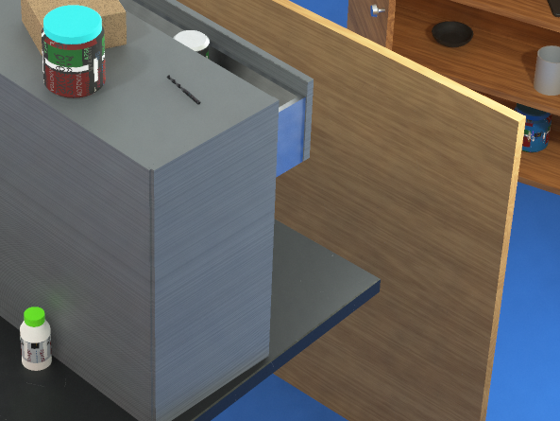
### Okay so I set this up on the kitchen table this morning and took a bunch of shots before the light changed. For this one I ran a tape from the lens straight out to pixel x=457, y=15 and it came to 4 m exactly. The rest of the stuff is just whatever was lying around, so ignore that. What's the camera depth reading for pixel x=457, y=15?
4 m.

